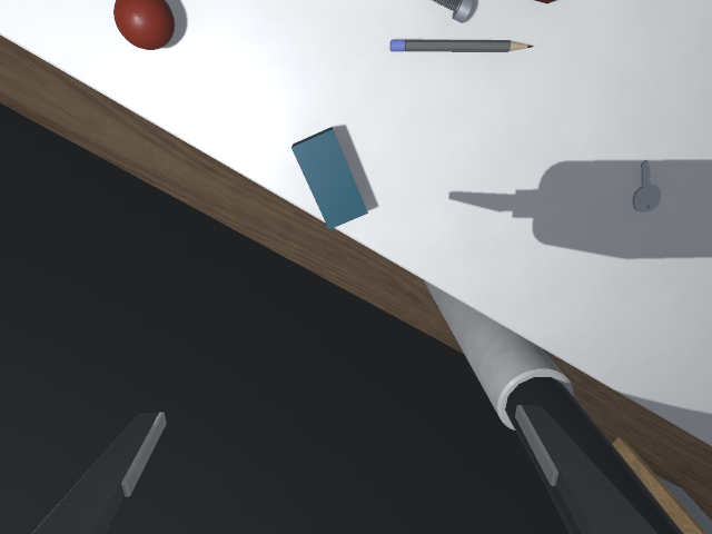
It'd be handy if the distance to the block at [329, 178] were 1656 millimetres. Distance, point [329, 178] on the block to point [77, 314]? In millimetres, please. About 408 mm
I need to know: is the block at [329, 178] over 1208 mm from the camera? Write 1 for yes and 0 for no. 0
